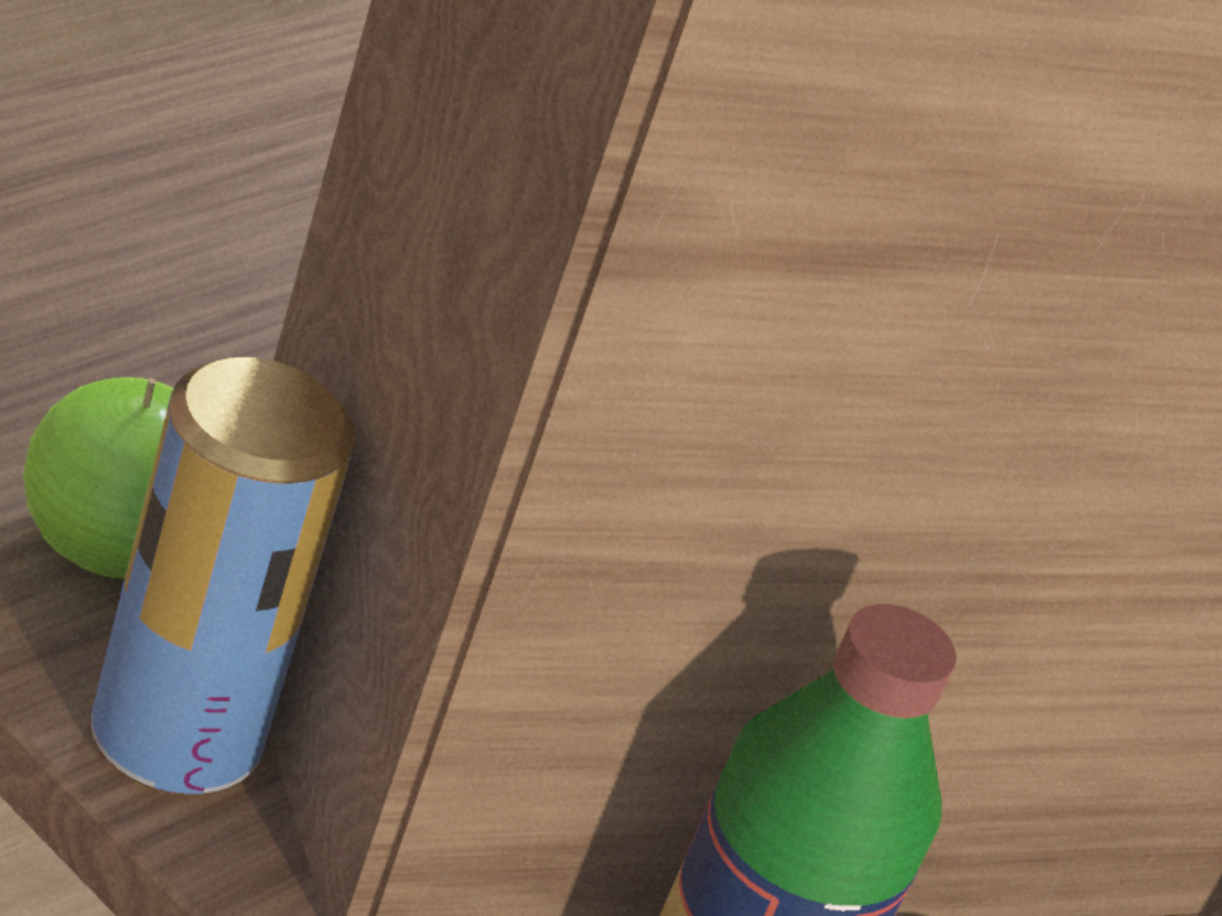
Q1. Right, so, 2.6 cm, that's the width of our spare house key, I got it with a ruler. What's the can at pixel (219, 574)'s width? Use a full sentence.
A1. The span of the can at pixel (219, 574) from edge to edge is 5.2 cm.

